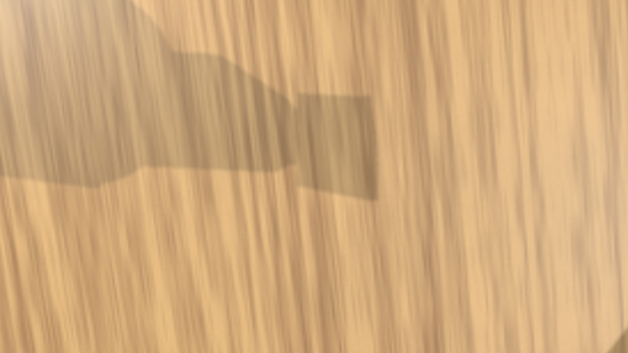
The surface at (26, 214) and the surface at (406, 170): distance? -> 133 mm
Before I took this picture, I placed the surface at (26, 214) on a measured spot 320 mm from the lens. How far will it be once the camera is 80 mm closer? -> 240 mm
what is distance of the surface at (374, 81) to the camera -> 294 mm
